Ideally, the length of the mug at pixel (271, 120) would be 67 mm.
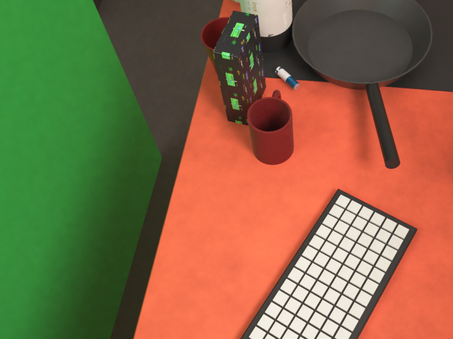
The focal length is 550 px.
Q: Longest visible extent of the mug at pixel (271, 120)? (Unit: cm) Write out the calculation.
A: Distance ≈ 84.7 cm
Opposite edges: (266, 97), (278, 164)
Size in pixels = √((278 - 266)² + (164 - 97)²) = 68 px
Actual size = distance × size in pixels / focal length = 84.7 × 68 / 550 = 10.5 cm
